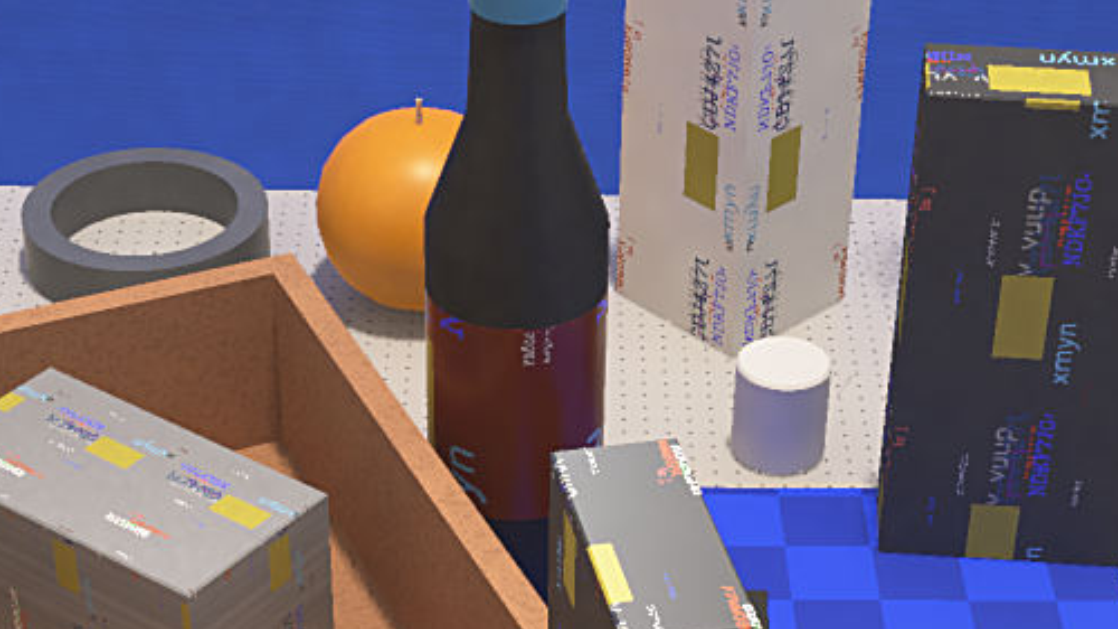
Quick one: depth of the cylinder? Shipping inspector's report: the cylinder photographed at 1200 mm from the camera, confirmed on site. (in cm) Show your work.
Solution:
Depth ≈ 120.0 cm (from the question)
So the depth is 120.0 cm.
